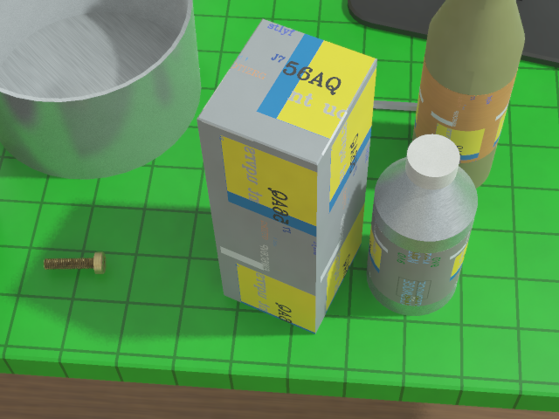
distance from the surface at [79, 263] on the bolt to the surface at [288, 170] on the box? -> 23.2 cm
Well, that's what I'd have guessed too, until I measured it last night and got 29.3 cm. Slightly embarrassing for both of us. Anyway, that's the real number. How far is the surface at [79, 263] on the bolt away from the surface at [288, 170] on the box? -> 29.3 cm
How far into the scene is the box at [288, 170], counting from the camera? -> 66.3 cm
